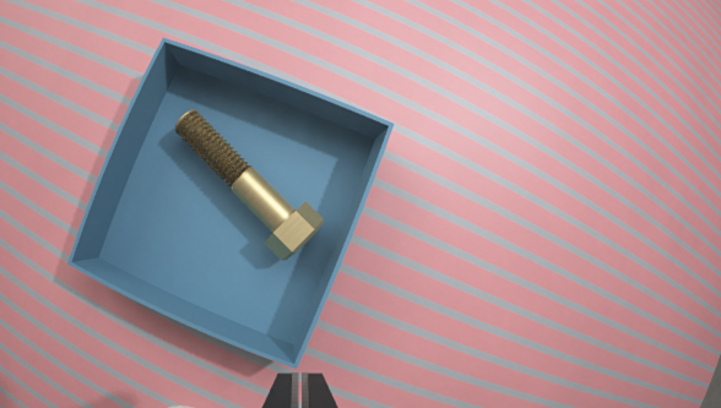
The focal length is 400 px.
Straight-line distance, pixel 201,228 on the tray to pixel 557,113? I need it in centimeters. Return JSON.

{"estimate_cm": 22.8}

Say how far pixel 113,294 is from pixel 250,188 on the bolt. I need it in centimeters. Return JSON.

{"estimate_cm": 10.2}

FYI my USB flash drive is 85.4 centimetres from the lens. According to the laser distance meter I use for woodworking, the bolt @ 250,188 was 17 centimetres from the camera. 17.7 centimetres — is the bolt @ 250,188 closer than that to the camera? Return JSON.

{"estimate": true}

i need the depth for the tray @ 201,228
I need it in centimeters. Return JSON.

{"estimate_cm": 18.3}

